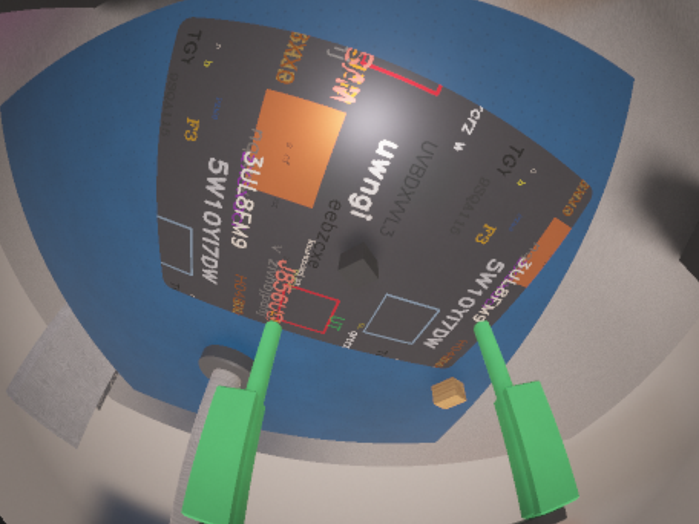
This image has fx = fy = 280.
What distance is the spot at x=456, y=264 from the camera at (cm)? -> 22.6 centimeters
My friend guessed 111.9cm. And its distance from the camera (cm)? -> 22.6 centimeters
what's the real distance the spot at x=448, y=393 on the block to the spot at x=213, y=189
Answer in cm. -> 35.4 centimeters
